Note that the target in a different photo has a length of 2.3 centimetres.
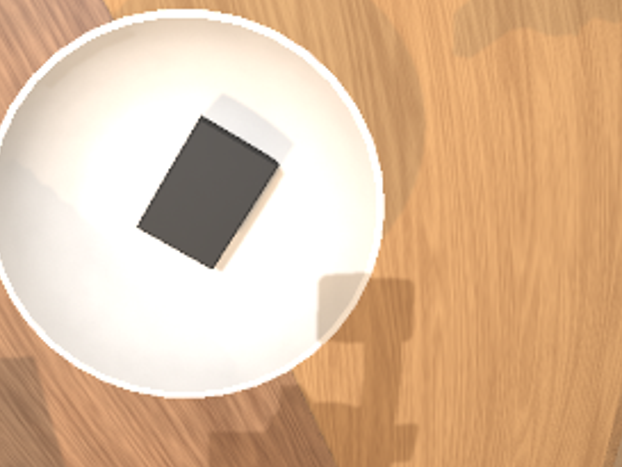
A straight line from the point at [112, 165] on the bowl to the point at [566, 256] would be 26 centimetres long.
